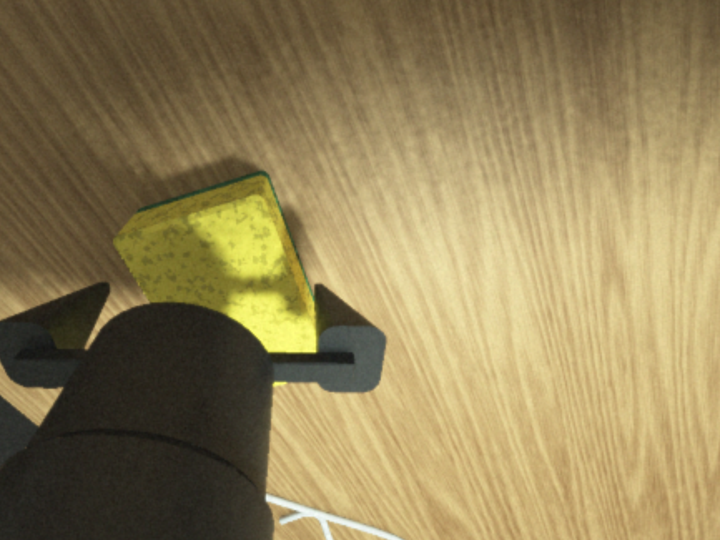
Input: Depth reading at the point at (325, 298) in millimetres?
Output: 160 millimeters
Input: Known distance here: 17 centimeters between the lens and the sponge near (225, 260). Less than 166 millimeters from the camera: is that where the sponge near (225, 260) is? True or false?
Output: False
